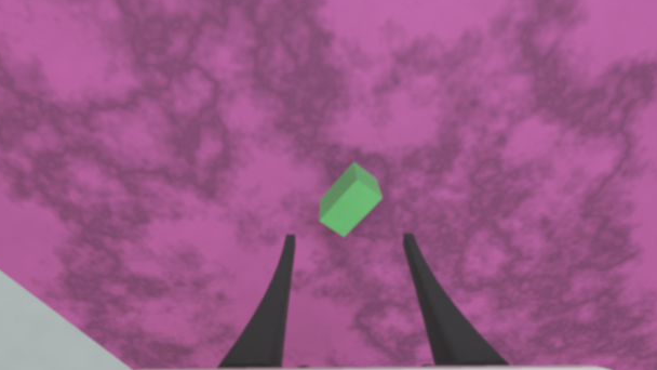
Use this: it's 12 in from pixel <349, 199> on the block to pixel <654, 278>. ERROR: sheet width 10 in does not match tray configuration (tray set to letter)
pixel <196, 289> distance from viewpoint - 12 in
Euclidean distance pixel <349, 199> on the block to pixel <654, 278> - 12 in
